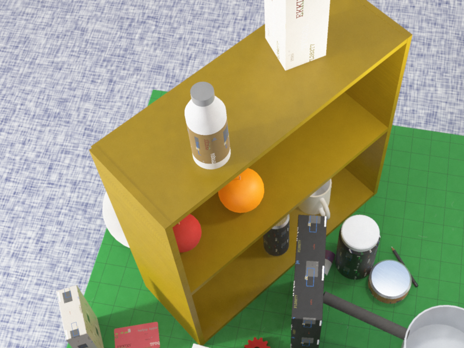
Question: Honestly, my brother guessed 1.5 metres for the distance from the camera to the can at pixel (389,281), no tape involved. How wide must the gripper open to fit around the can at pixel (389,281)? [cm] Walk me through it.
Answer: Depth ≈ 148.9 cm
Edge pixels: (370, 273), (409, 289)
Span in pixels = √((409 - 370)² + (289 - 273)²) = 42 px
Focal length ≈ 740 px
Real span = depth × span in pixels / focal length = 148.9 × 42 / 740 = 8.5 cm
